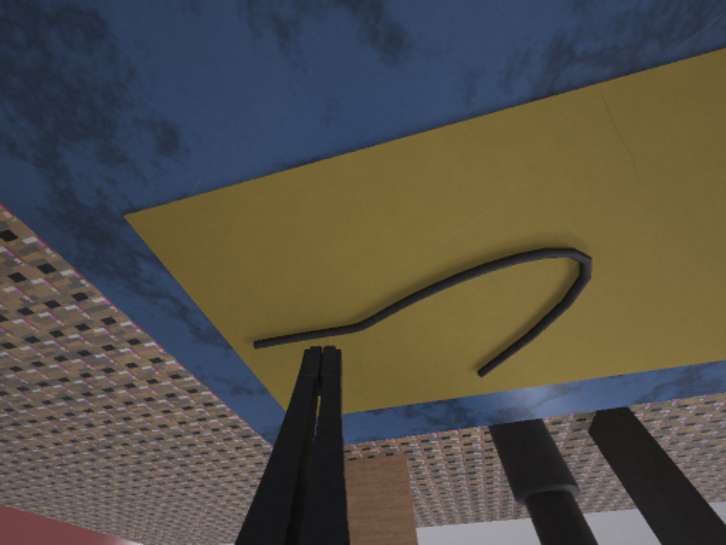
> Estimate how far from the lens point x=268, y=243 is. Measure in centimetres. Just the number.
16.2
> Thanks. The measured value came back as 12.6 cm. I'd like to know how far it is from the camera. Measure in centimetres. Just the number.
12.6
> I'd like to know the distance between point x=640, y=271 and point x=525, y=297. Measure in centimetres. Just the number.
5.6
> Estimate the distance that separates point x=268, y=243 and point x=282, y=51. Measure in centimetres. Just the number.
7.3
